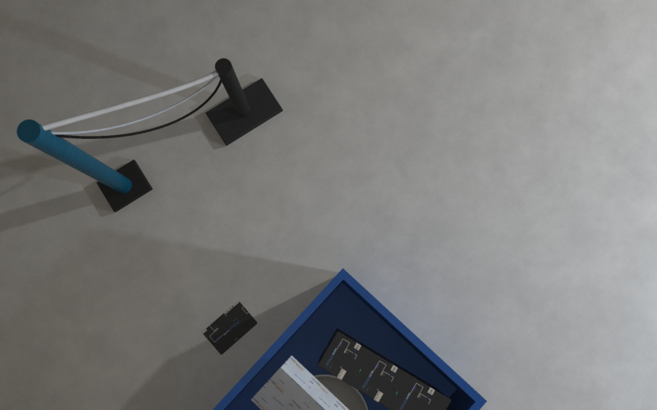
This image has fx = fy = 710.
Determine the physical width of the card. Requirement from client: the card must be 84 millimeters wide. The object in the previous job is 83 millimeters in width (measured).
Roughly 52 millimeters
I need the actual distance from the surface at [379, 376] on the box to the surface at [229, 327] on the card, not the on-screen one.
Roughly 314 millimeters
